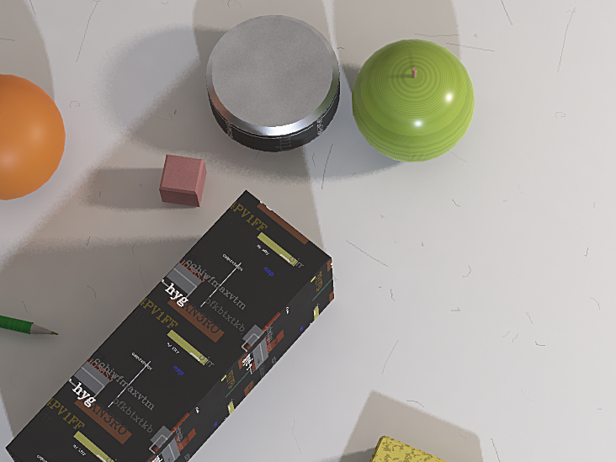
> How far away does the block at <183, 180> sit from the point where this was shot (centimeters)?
127.1cm
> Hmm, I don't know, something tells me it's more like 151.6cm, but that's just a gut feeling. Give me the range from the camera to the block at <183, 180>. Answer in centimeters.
127.1cm
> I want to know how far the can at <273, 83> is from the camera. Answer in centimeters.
128.1cm
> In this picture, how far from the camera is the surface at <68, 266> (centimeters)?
127.9cm
